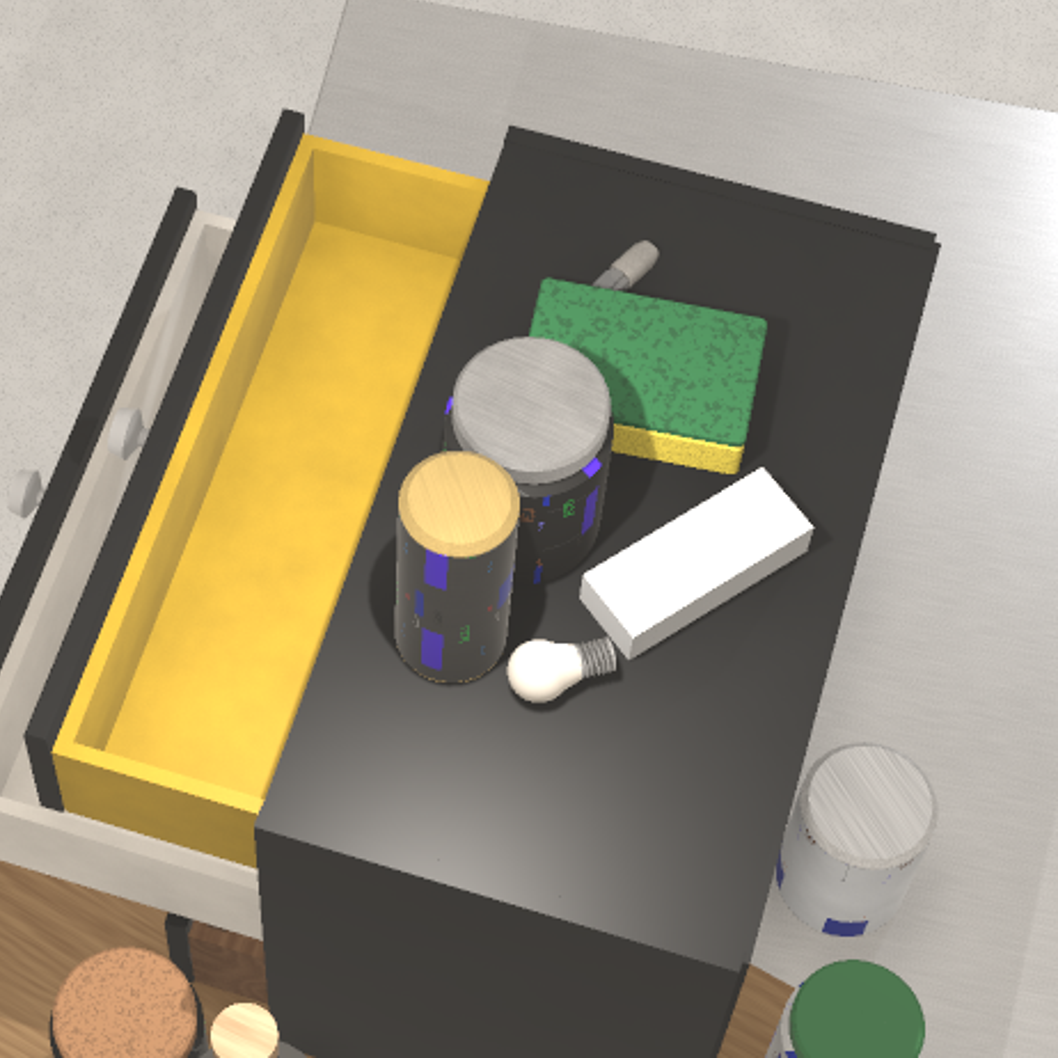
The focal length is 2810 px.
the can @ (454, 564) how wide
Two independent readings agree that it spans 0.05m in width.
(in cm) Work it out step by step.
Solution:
Real size = 5.0 cm, as given
There's nothing to calculate: the width is 5.0 cm.
